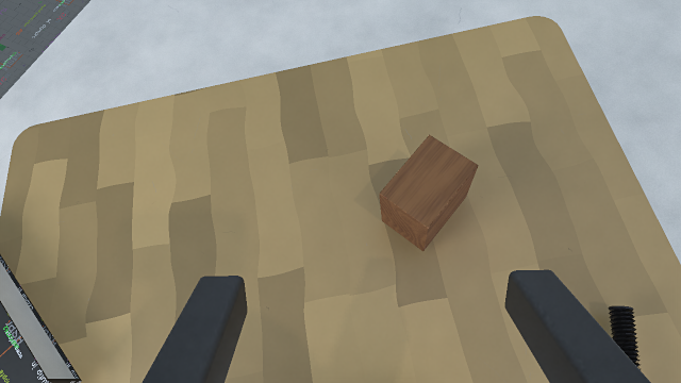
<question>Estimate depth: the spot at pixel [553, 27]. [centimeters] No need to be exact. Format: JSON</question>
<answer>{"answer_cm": 32}</answer>
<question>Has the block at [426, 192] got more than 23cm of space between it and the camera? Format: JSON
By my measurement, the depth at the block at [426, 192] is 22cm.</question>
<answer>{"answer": false}</answer>
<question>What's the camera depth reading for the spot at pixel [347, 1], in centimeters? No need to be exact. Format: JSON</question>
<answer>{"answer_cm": 34}</answer>
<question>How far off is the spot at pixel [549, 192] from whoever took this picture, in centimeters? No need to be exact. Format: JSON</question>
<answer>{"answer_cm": 26}</answer>
